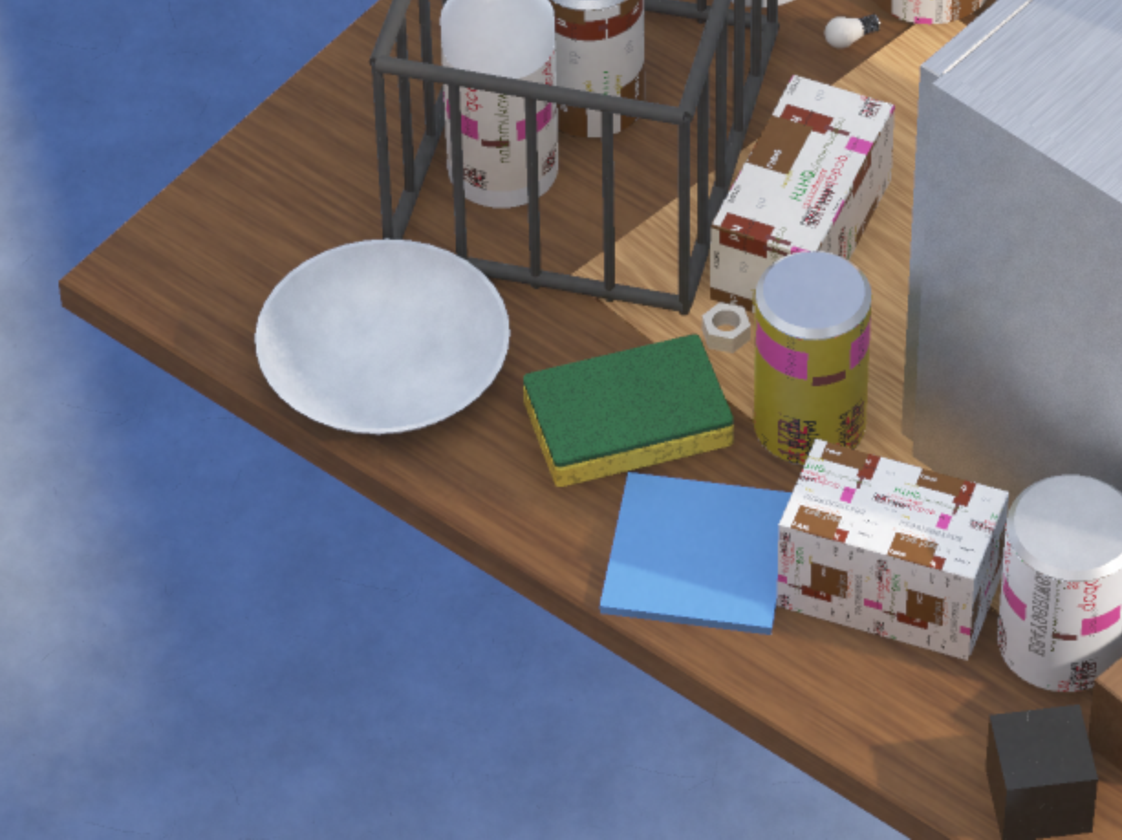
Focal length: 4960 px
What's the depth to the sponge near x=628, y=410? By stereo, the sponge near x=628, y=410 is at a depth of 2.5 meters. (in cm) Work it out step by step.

Distance from the camera = 250.0 cm (given)
There's nothing to calculate: the depth is 250.0 cm.
